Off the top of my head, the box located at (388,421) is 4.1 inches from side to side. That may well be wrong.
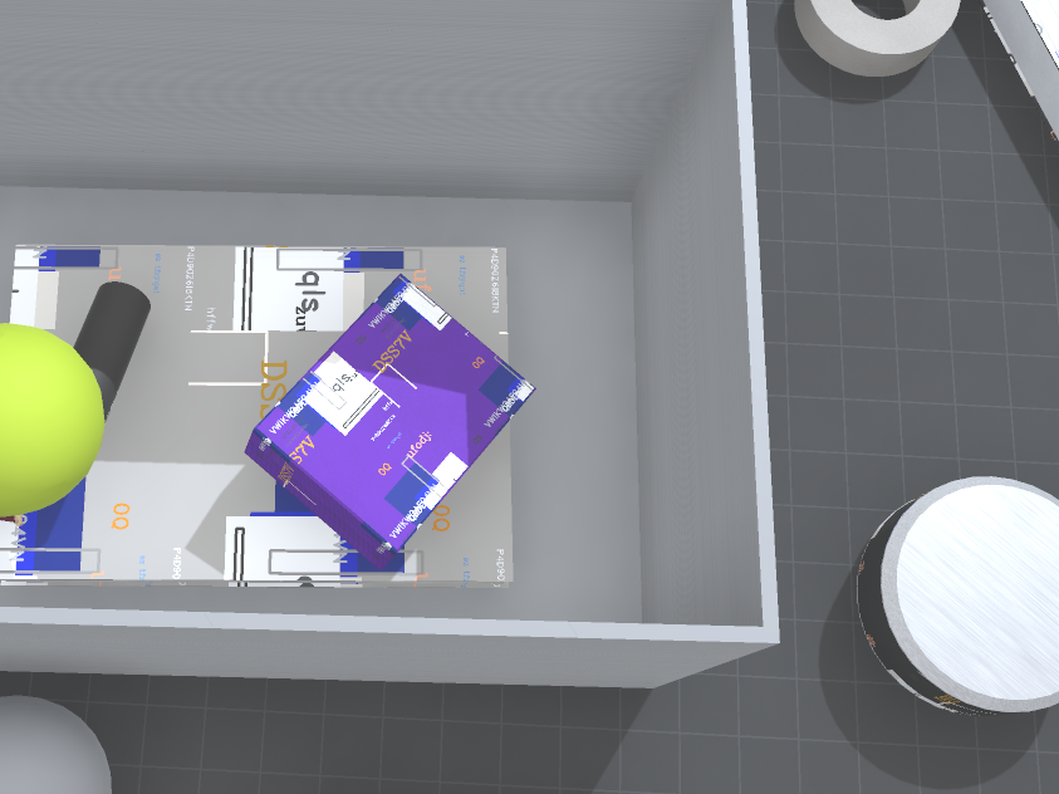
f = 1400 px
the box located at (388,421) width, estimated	3.4 inches.
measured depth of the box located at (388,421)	19.5 inches.
